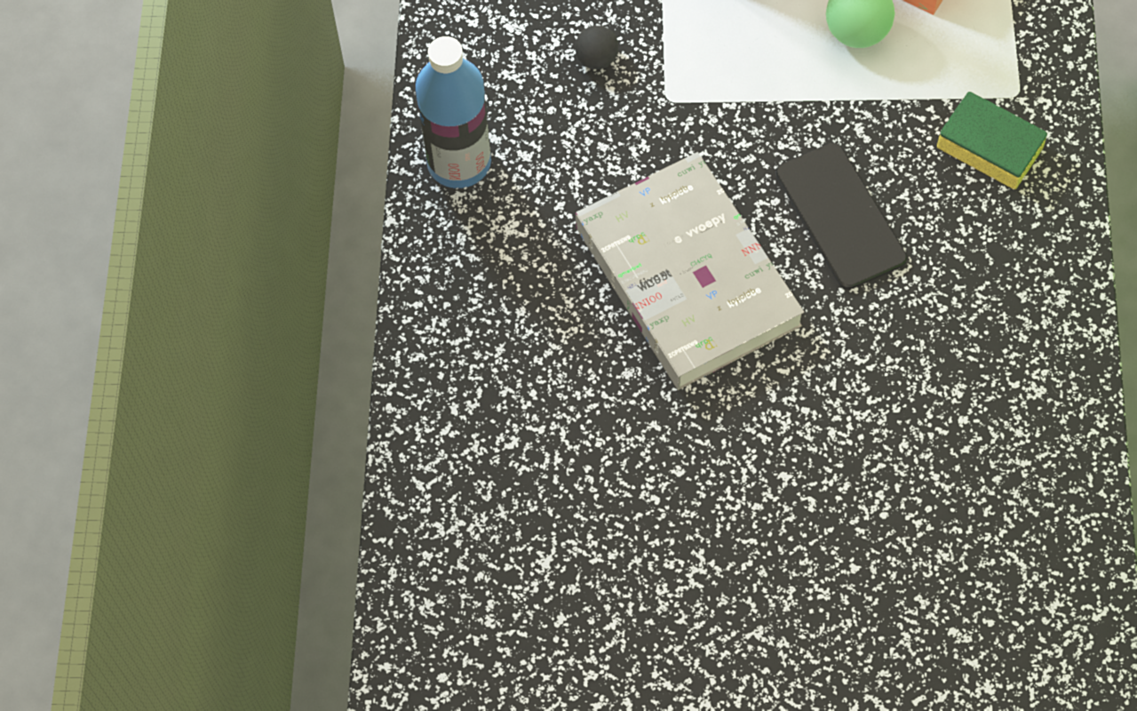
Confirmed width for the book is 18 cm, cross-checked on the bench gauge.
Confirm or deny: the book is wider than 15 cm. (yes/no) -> yes
